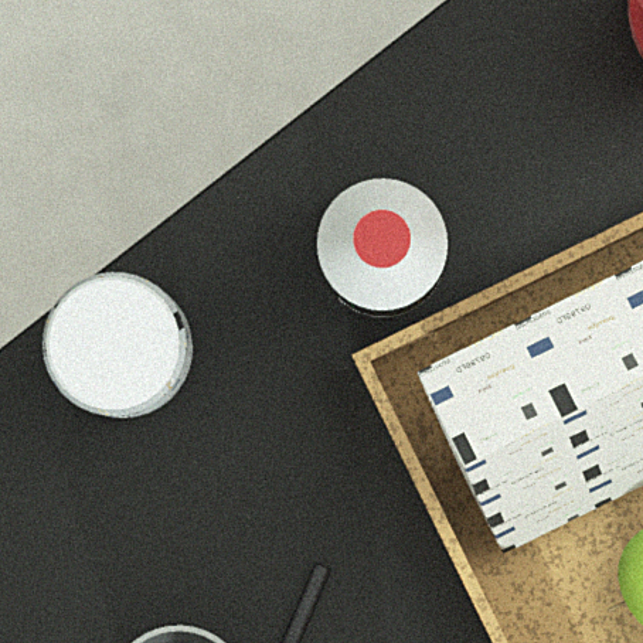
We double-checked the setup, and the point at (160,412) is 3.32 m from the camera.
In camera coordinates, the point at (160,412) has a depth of 3.32 m.
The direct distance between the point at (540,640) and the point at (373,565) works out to 0.12 m.
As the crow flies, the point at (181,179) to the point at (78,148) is 0.09 m.
